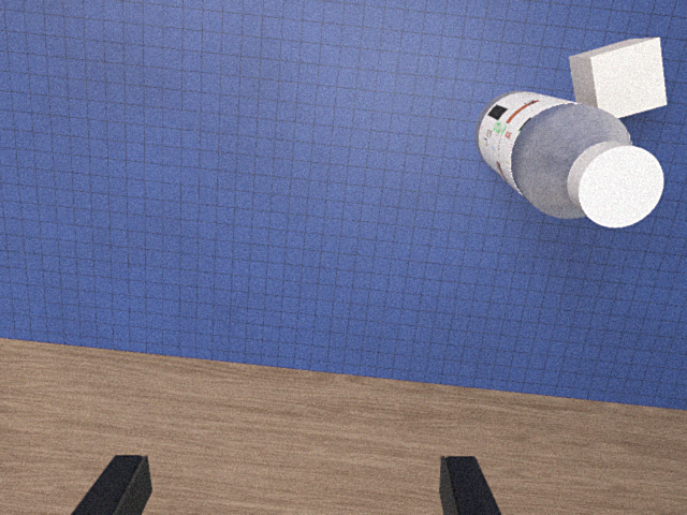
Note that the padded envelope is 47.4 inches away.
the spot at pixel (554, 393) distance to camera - 16.6 inches
